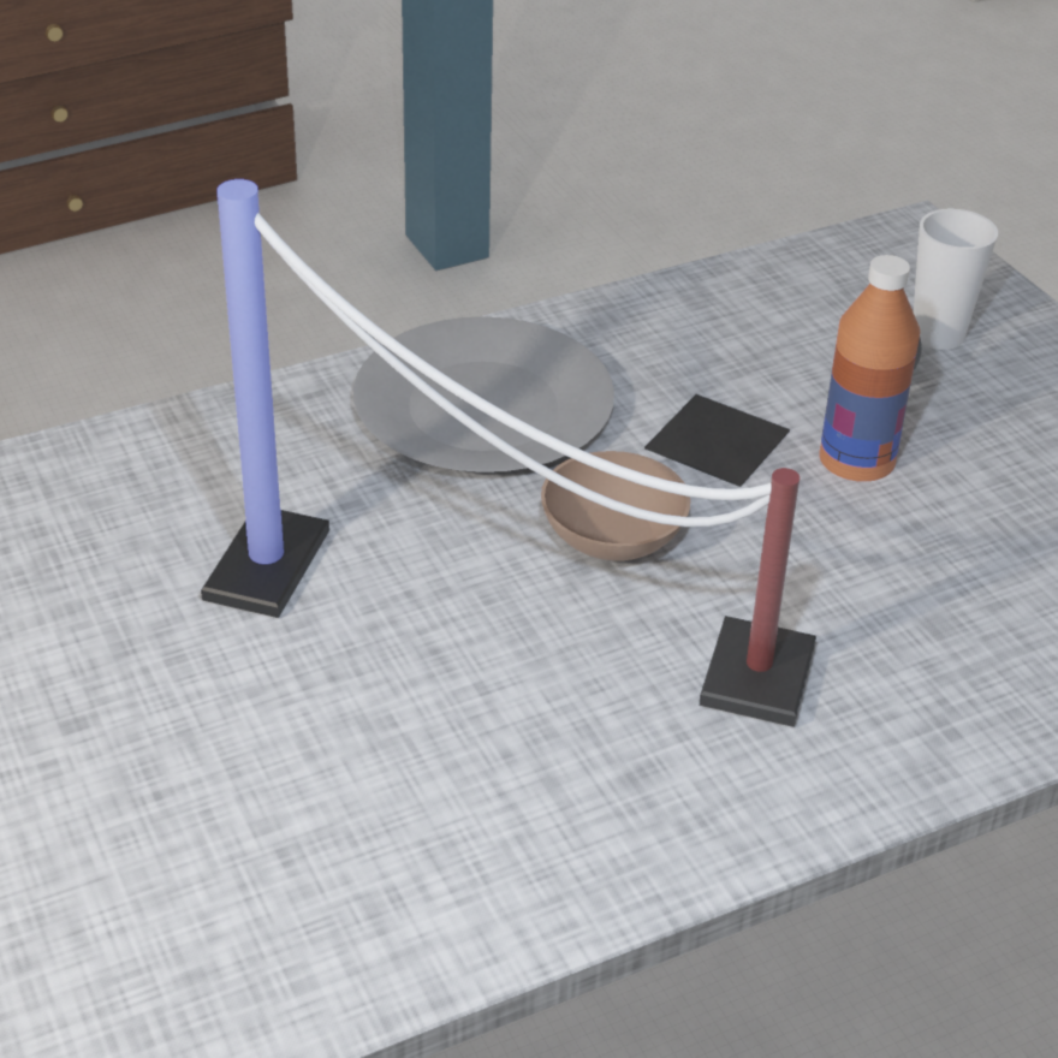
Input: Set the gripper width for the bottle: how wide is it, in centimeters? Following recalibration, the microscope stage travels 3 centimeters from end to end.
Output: 6 centimeters
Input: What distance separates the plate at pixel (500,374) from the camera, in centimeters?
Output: 168 centimeters
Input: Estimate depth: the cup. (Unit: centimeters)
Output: 166 centimeters
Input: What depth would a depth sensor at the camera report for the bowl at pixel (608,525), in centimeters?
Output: 151 centimeters
